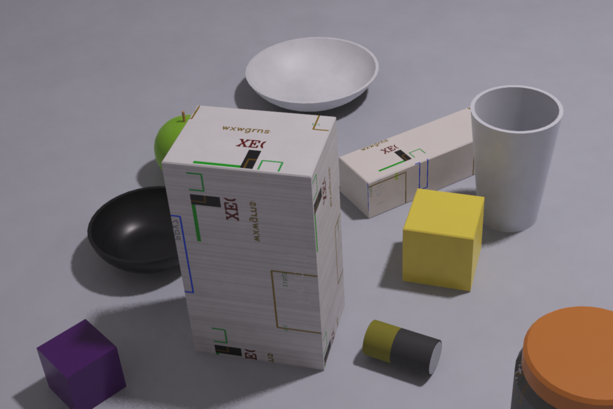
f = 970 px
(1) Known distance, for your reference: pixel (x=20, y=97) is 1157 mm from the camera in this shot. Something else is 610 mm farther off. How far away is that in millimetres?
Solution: 1767 mm.
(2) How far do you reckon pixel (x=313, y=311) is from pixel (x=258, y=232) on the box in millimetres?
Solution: 81 mm.
